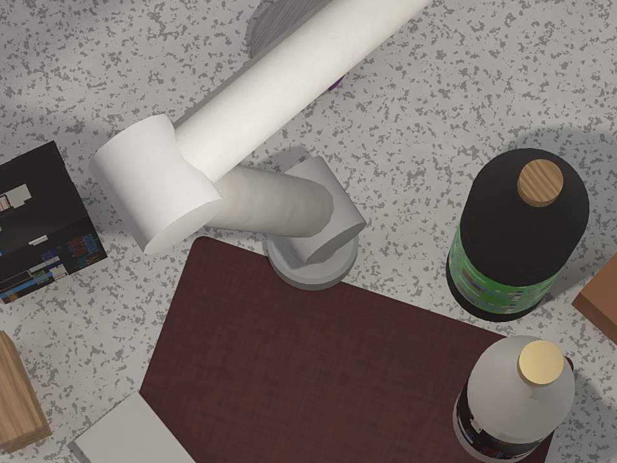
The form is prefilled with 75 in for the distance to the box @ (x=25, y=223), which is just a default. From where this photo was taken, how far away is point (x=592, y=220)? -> 67 in
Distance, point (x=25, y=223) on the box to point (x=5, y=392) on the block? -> 6 in
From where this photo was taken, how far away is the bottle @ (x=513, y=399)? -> 56 in
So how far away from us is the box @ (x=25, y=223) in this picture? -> 60 in
